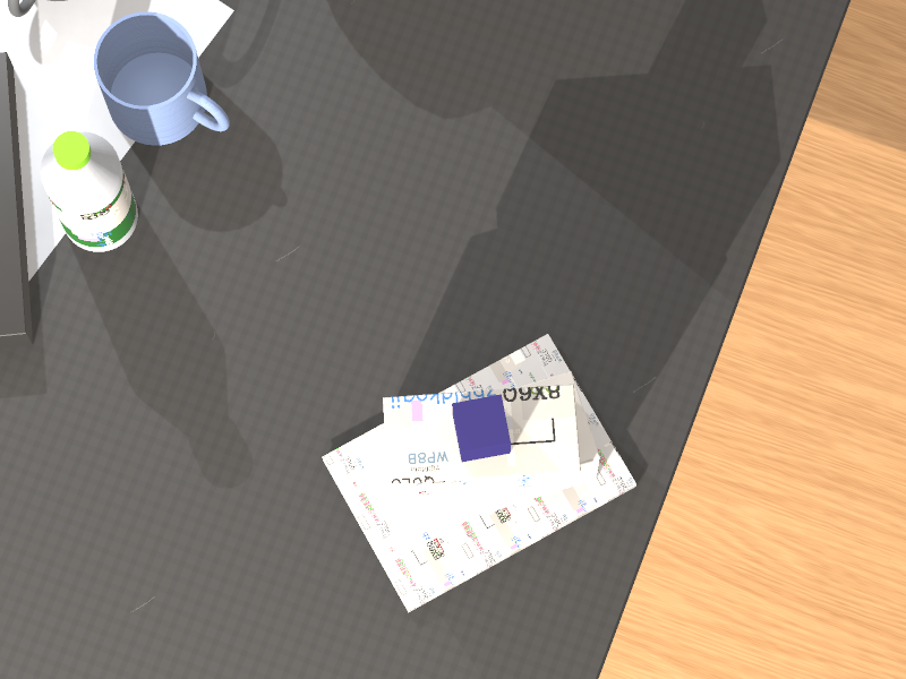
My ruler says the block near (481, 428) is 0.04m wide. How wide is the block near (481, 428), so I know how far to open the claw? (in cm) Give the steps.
Actual size = 4.0 cm (your figure)
There's nothing to calculate: the width is 4.0 cm.
